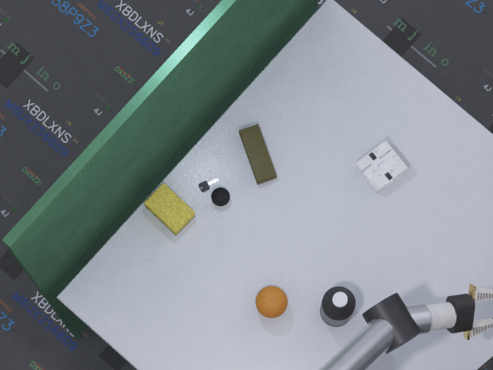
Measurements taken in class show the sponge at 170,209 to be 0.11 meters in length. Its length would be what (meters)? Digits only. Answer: 0.11
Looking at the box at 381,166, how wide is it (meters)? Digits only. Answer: 0.09
